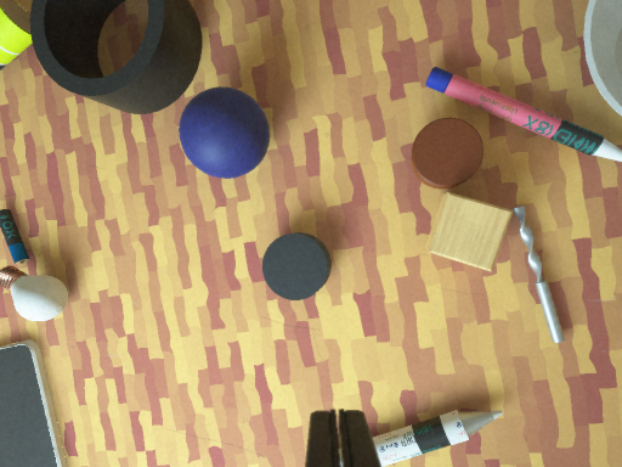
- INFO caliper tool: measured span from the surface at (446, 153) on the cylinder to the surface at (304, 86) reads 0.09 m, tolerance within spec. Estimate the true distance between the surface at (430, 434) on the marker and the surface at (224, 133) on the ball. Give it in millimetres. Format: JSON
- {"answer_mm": 186}
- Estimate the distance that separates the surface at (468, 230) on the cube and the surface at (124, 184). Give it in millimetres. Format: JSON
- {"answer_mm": 208}
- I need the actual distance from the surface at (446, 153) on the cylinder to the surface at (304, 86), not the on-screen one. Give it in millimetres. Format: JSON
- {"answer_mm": 90}
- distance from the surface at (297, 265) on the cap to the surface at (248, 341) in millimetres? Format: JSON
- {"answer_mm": 61}
